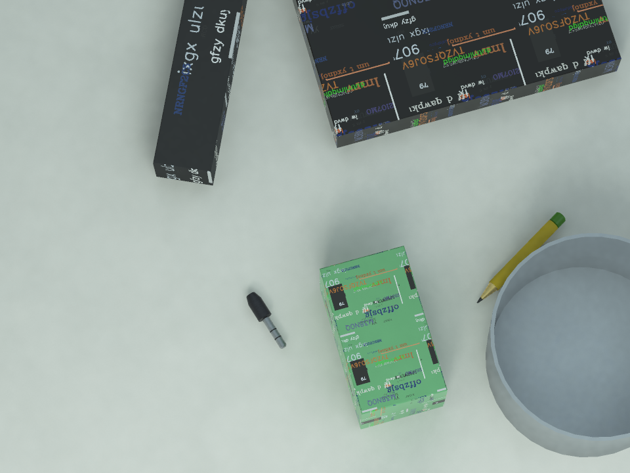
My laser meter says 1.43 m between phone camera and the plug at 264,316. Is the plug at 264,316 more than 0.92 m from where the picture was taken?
yes
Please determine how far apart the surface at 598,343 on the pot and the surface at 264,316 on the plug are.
0.21 m
